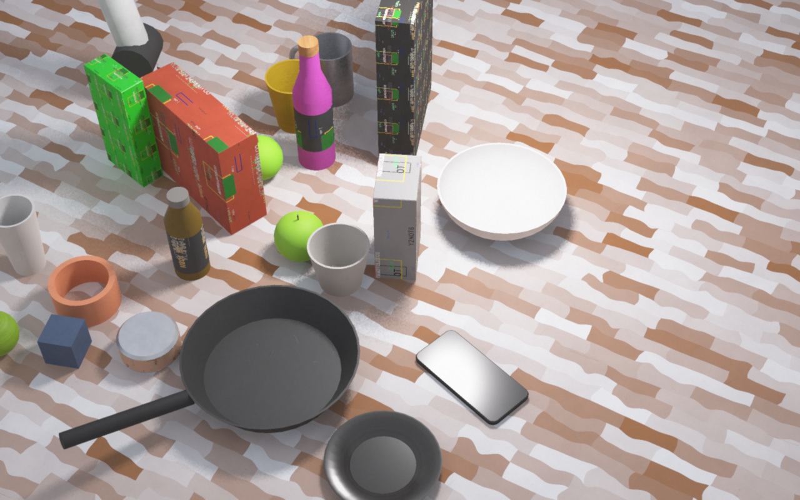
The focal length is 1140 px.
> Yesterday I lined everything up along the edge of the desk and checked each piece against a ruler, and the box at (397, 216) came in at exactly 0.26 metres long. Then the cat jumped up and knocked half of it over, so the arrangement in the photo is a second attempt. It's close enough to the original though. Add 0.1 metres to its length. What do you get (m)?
0.36 metres.
